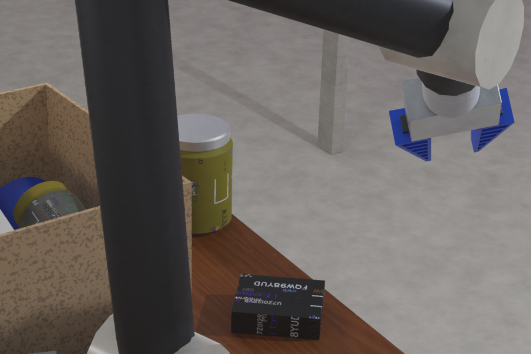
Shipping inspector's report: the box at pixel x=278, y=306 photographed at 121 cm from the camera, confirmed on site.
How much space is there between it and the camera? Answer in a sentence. I'll go with the given 121 cm.
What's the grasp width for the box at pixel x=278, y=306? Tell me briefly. 9 cm
